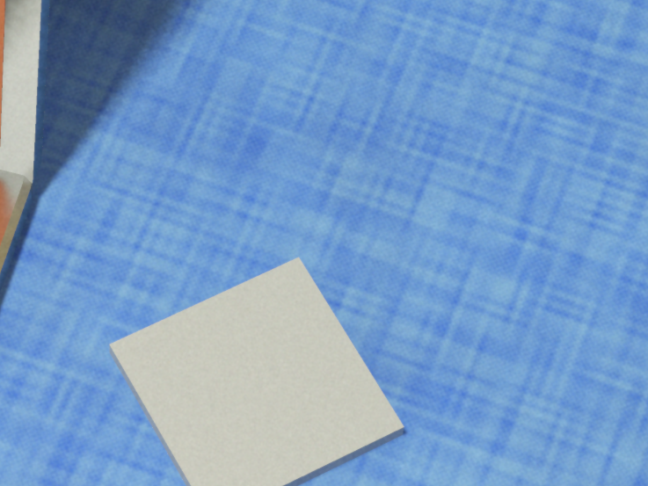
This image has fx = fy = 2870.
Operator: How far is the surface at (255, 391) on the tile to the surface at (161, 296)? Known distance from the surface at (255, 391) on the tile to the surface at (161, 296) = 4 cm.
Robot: 4 cm
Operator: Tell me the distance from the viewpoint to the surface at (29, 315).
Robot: about 76.9 cm
